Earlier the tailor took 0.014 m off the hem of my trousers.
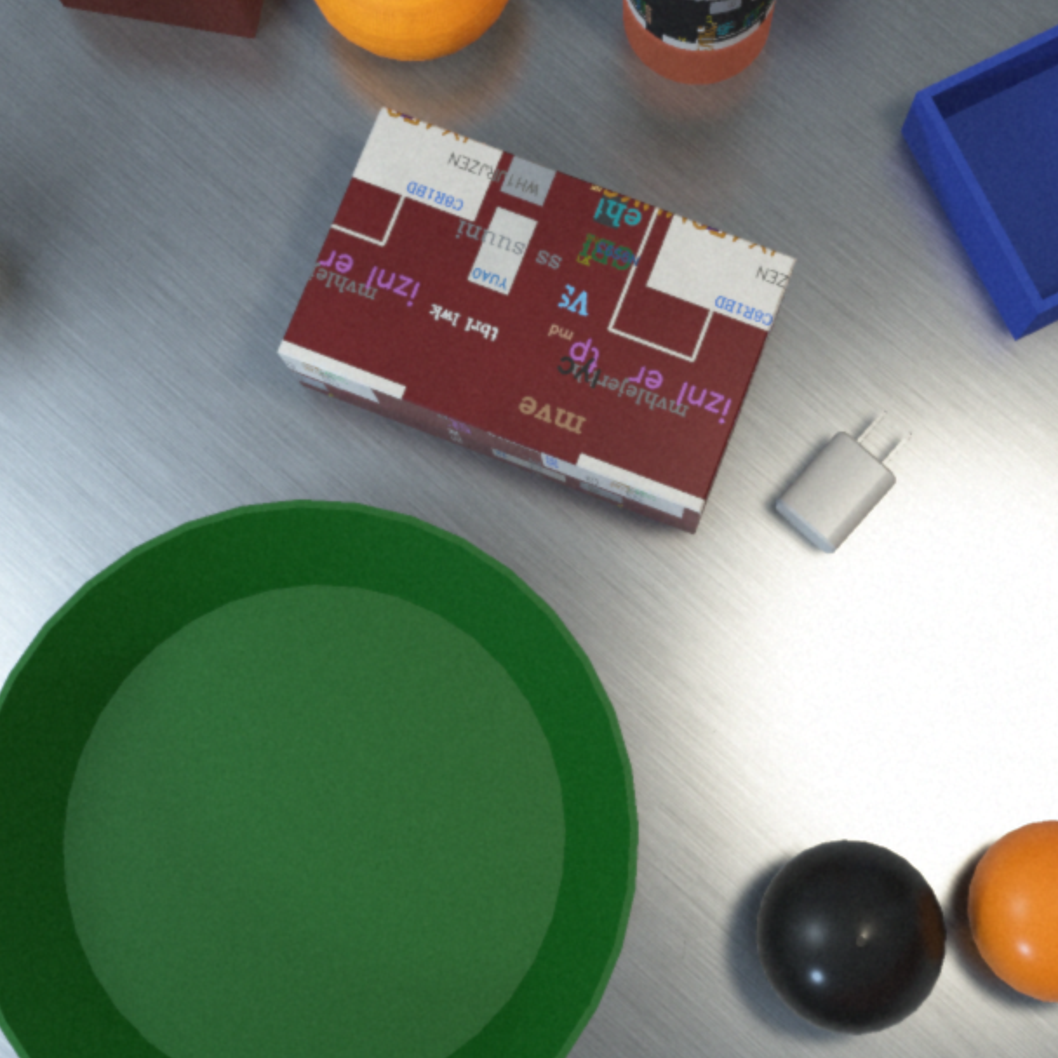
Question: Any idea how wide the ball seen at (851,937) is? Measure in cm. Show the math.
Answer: Distance from the camera ≈ 74.3 cm
Opposite edges: (756, 937), (945, 937)
Span in the image = 945 - 756 = 189 px
Focal length ≈ 2150 px
True span = distance from the camera × span in the image / focal length = 74.3 × 189 / 2150 = 6.5 cm
